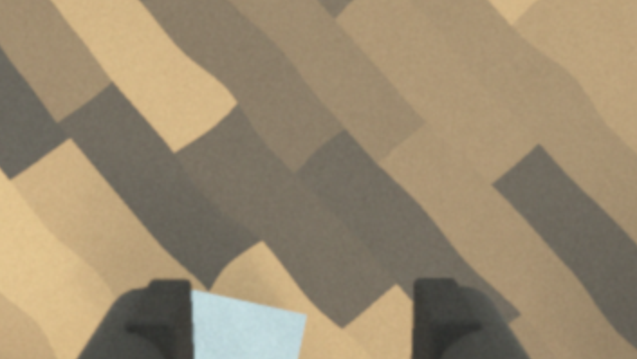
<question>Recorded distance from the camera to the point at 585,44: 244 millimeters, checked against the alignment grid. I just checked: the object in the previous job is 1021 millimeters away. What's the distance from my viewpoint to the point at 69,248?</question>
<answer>That's 213 millimeters.</answer>
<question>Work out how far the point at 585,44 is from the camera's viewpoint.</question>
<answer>Using the given value, 244 millimeters.</answer>
